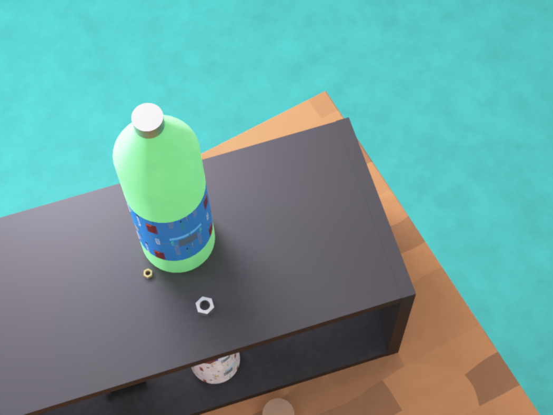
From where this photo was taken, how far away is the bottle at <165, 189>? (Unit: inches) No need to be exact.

Somewhere near 45 inches.

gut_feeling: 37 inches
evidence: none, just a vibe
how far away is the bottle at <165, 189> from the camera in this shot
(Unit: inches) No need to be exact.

Somewhere near 45 inches.

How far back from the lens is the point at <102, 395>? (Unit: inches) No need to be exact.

I'd estimate 60 inches.

